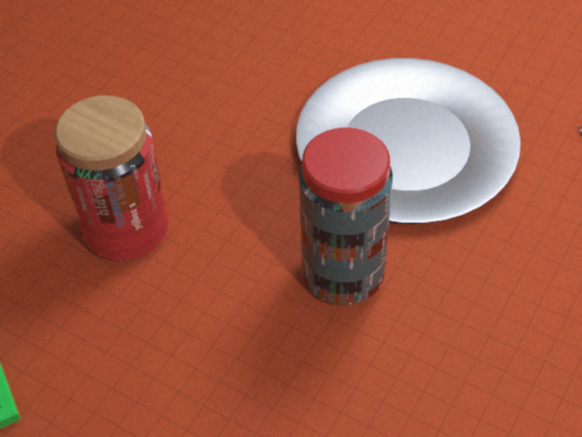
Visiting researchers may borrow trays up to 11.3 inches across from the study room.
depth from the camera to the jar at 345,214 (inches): 27.5
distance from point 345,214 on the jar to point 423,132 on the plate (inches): 9.5
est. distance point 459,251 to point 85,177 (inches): 12.6
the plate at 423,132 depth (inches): 35.8
